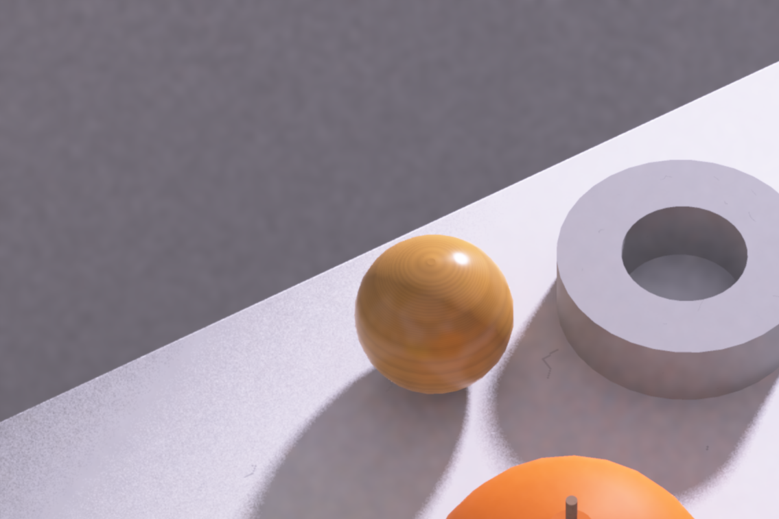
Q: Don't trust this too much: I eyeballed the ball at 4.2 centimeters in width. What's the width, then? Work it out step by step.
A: Distance from the camera ≈ 62.6 cm
Opposite edges: (354, 314), (513, 314)
Apparent span = 513 - 354 = 159 px
Focal length ≈ 2540 px
True span = distance from the camera × apparent span / focal length = 62.6 × 159 / 2540 = 3.9 cm
